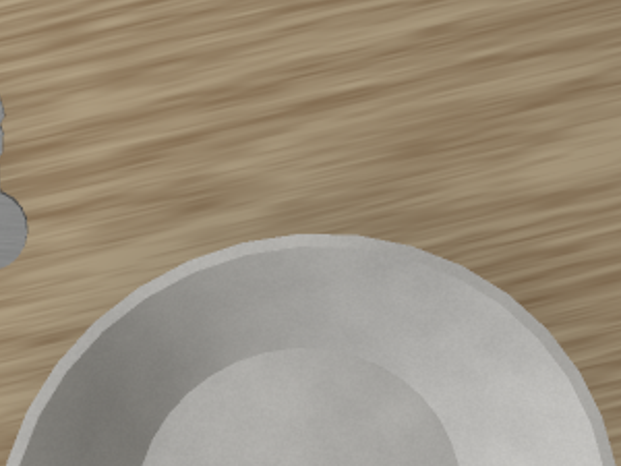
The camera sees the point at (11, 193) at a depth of 25 cm.
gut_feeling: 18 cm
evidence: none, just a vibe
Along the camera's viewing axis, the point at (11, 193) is 25 cm out.
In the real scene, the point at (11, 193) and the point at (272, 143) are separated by 7 cm, point to point.
